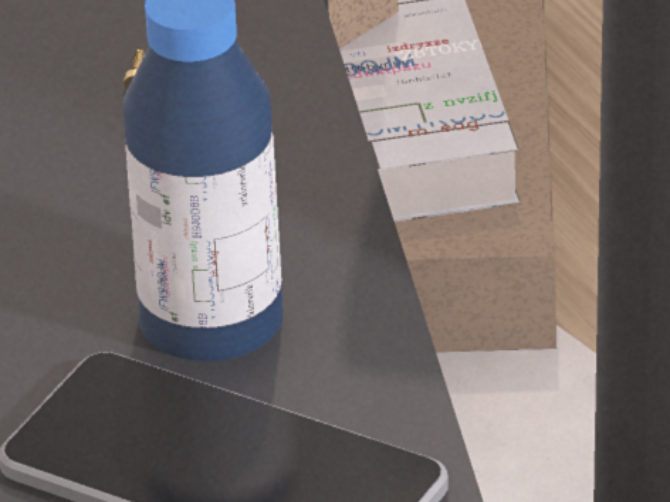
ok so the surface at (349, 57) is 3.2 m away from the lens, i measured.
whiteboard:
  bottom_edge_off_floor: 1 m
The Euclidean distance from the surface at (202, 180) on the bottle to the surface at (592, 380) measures 0.6 m.
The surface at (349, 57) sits 3.2 m from the camera.
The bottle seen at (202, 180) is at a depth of 2.5 m.
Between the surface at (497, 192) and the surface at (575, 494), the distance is 0.2 m.
